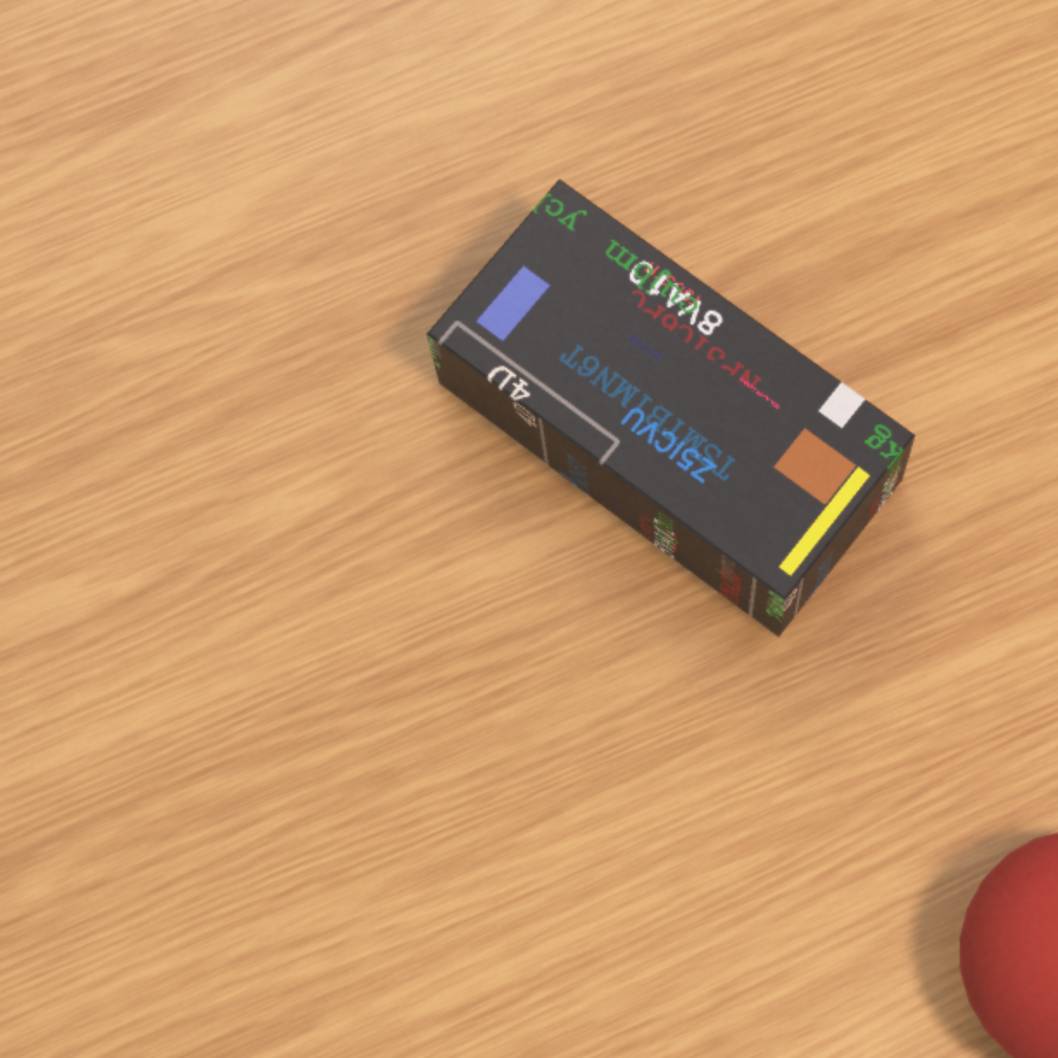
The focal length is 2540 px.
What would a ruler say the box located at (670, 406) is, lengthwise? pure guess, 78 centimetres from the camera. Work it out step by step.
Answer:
Distance ≈ 77.4 cm
Opposite edges: (486, 266), (853, 541)
Span in the image = √((853 − 486)² + (541 − 266)²) = 459 px
Real span = distance × span in the image ÷ focal length = 77.4 × 459 ÷ 2540 = 14.0 cm
